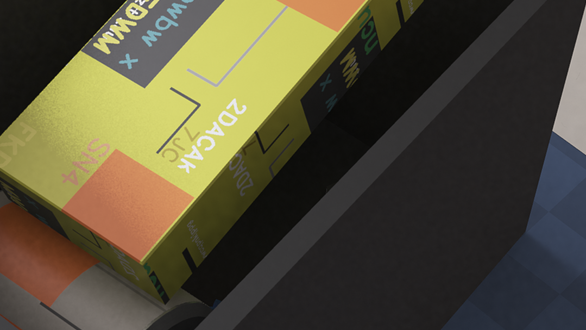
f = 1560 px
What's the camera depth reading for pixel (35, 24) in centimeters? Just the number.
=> 70
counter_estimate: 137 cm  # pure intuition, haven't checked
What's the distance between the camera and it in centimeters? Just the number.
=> 70
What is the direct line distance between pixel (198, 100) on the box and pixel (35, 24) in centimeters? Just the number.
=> 12
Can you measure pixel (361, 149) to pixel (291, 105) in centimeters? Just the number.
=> 25
